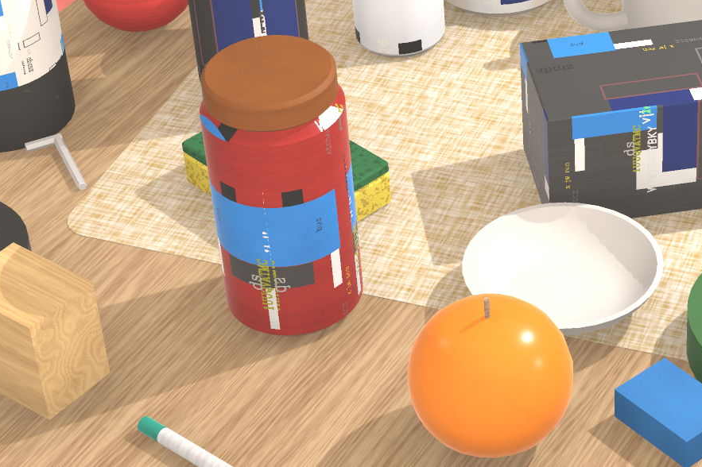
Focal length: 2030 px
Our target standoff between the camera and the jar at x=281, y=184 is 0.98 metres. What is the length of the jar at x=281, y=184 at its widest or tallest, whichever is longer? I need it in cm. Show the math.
Distance: about 96.4 cm
Endpoints: (262, 36), (305, 334)
Size in pixels = sqrt((305 - 262)^2 + (334 - 36)^2) = 301 px
True size = distance * size in pixels / focal length = 96.4 * 301 / 2030 = 14.3 cm
